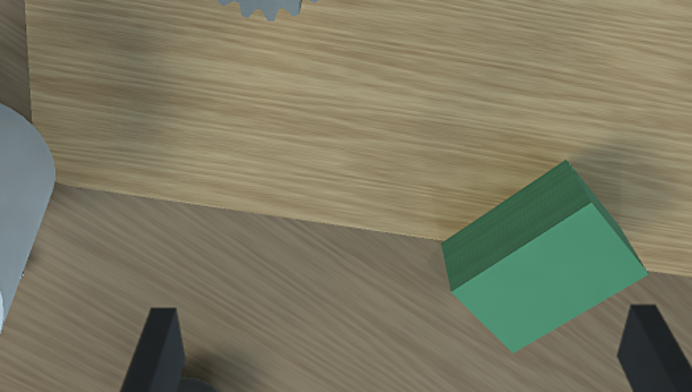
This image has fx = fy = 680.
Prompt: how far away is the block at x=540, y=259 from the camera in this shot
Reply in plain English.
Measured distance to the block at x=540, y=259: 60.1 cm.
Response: 60.1 cm.

